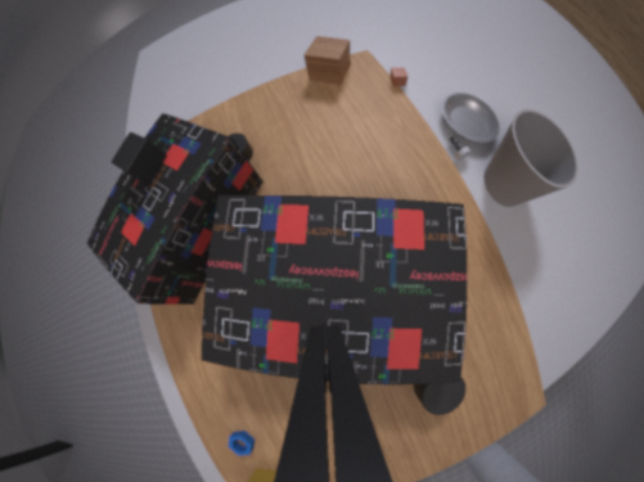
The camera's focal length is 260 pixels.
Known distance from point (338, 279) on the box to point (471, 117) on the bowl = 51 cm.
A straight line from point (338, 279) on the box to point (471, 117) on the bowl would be 51 cm long.
